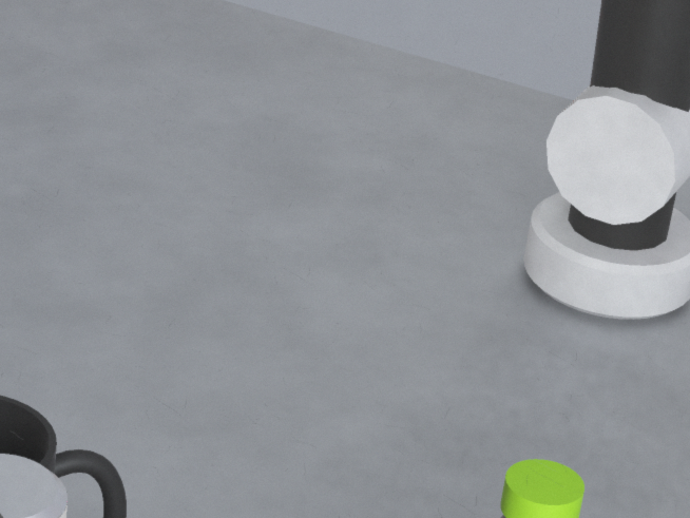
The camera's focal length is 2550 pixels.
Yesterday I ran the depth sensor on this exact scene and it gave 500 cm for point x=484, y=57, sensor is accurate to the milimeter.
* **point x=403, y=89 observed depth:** 231 cm
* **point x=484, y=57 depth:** 500 cm
